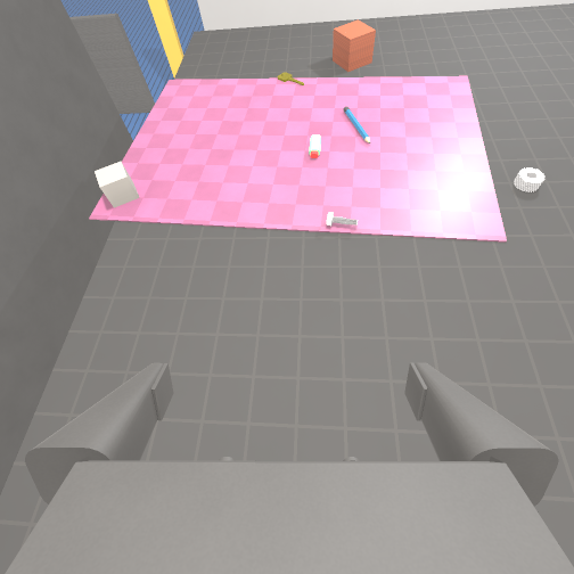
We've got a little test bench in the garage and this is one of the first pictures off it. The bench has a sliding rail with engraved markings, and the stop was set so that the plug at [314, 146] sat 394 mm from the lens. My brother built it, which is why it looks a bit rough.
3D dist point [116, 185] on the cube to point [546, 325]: 417 mm.
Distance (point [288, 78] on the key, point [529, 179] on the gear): 336 mm.
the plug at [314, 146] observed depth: 394 mm.
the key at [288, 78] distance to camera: 487 mm.
